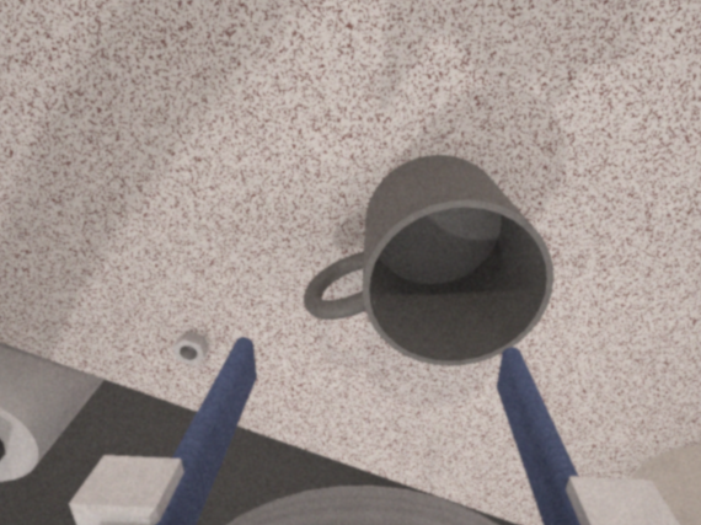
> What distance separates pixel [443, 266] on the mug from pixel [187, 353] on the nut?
186 mm
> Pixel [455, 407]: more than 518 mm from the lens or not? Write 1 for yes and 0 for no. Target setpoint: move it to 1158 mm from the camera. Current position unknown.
0
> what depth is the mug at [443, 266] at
275 mm
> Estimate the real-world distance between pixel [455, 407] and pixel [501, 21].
256 mm
